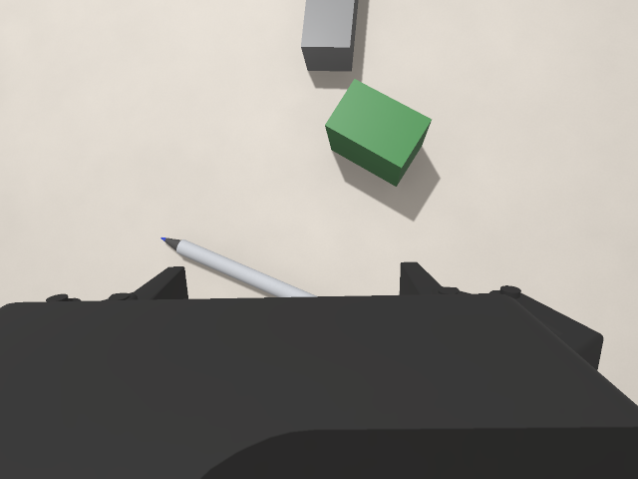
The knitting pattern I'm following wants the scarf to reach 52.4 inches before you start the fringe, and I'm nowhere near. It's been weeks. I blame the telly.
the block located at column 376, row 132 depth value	6.9 inches
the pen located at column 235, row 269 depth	7.9 inches
